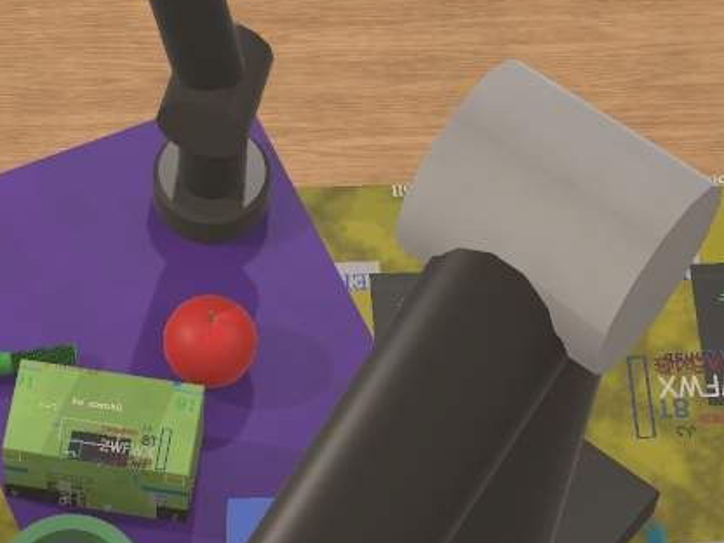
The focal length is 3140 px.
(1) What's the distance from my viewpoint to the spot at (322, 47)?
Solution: approx. 3.38m
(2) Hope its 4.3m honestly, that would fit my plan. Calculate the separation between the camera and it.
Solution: approx. 3.38m
